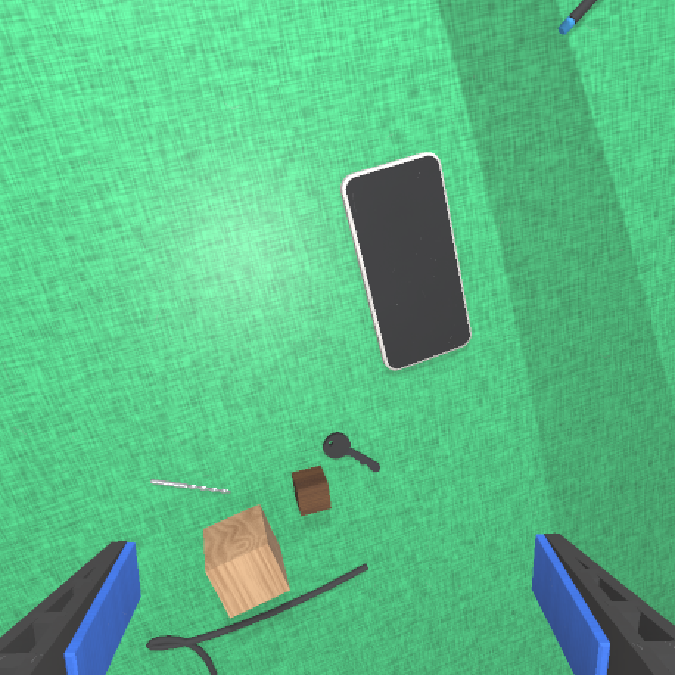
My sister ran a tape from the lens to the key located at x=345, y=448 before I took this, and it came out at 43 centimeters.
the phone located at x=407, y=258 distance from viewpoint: 39 centimeters
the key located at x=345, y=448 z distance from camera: 43 centimeters
